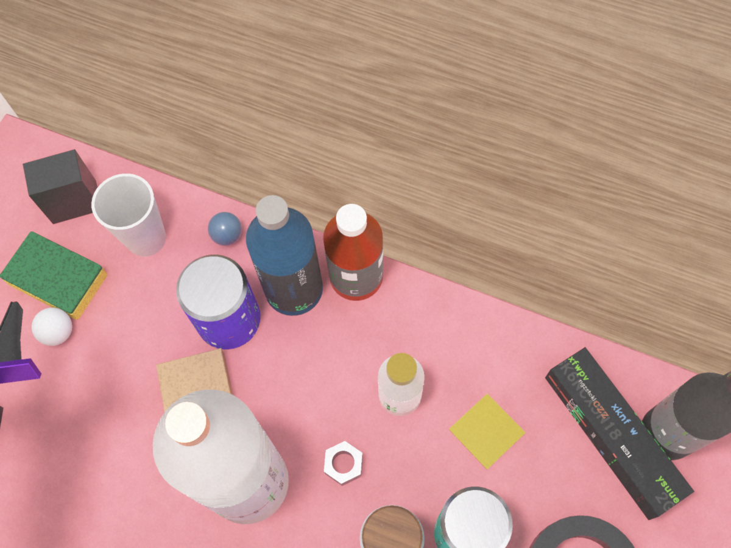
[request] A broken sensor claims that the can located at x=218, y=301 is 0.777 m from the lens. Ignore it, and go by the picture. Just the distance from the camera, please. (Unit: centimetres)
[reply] Roughly 89.4 centimeters
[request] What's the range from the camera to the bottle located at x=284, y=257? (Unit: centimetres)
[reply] Roughly 85.7 centimeters
